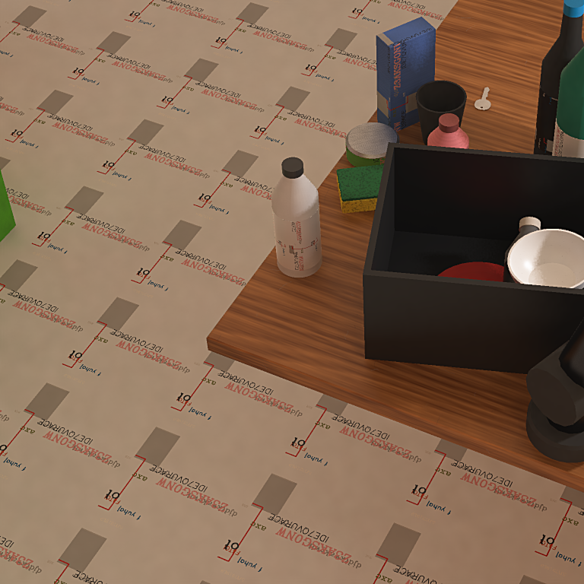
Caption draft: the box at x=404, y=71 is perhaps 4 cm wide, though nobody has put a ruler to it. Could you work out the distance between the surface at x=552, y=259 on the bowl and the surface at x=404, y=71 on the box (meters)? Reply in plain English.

The surface at x=552, y=259 on the bowl and the surface at x=404, y=71 on the box are 0.44 m apart.

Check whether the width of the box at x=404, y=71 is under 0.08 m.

No

